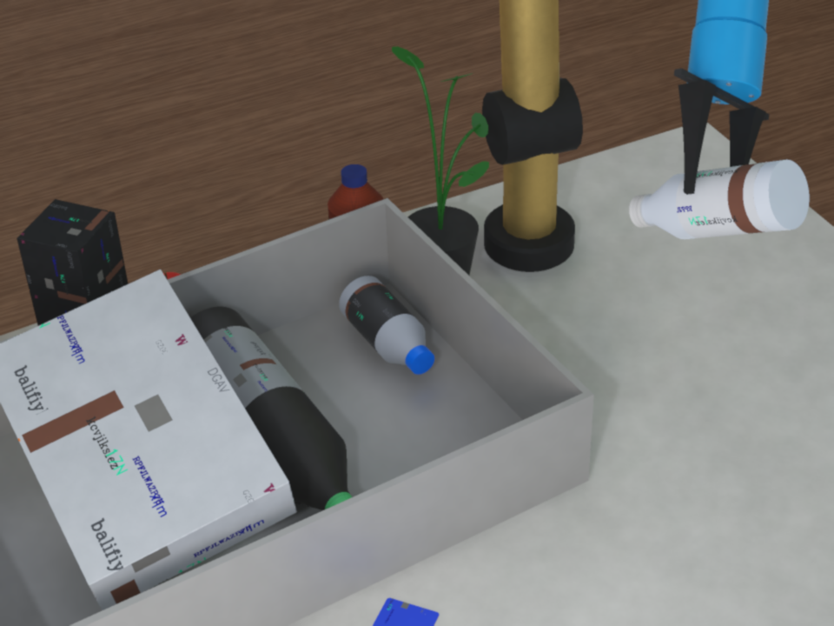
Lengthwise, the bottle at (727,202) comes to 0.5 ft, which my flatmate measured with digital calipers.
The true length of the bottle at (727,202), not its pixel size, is 0.5 ft.
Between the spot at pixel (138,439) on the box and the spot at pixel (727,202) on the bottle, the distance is 1.7 ft.
